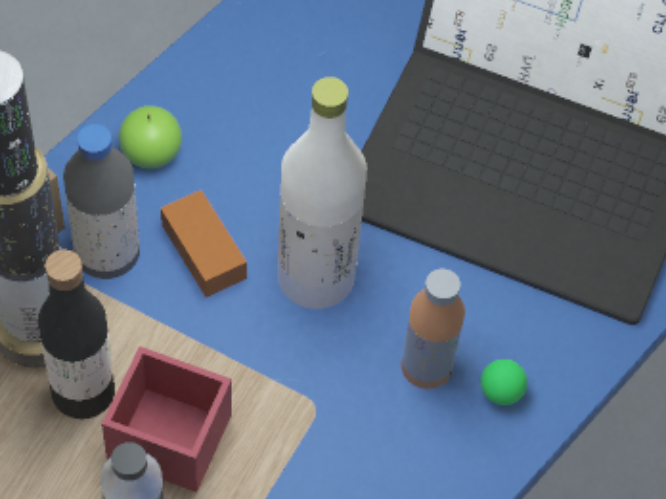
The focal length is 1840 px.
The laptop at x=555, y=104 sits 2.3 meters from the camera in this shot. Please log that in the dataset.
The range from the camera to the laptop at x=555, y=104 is 2.3 meters.
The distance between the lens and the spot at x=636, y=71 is 2.23 meters.
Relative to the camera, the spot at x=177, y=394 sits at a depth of 2.06 meters.
